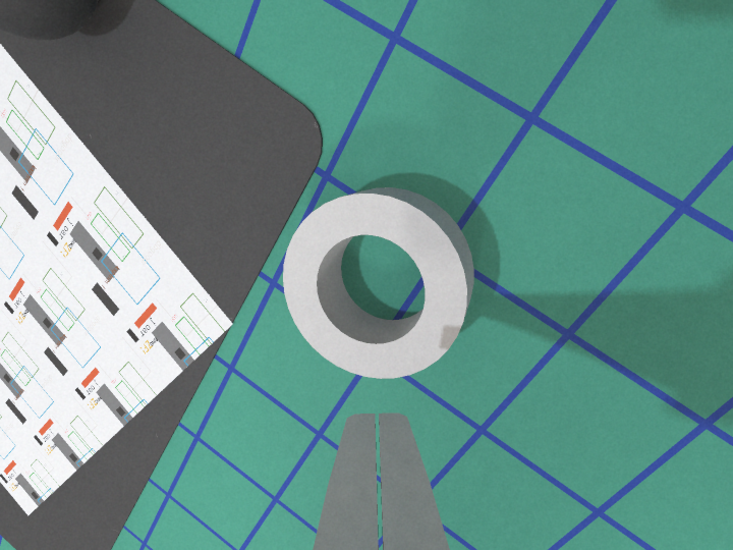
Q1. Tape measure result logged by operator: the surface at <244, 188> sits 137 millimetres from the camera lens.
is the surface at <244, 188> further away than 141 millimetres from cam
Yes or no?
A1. No

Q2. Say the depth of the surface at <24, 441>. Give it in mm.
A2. 218 millimetres

